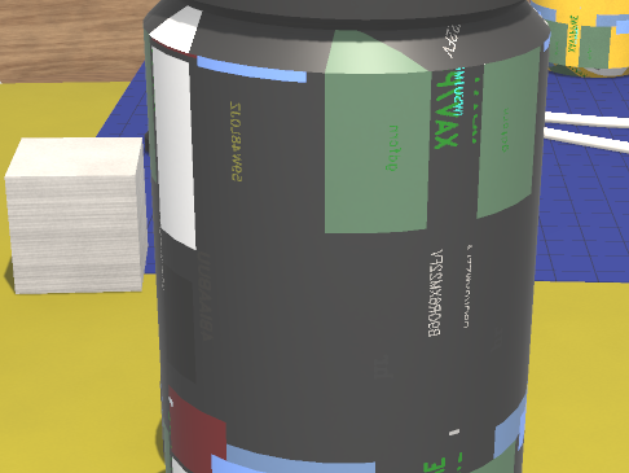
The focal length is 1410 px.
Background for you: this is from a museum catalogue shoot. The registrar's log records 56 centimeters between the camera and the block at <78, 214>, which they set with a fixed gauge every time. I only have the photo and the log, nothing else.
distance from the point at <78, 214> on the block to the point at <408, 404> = 29 centimeters.
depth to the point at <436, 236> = 28 centimeters.
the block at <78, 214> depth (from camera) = 56 centimeters.
